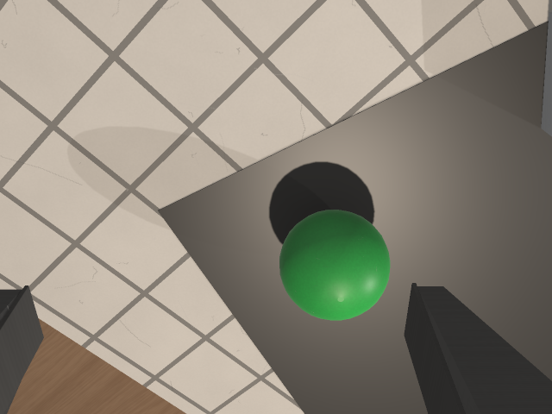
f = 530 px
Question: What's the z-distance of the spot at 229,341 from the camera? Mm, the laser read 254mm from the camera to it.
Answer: 254mm

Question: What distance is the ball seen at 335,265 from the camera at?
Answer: approx. 185mm

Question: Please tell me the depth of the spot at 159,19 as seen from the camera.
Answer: approx. 182mm

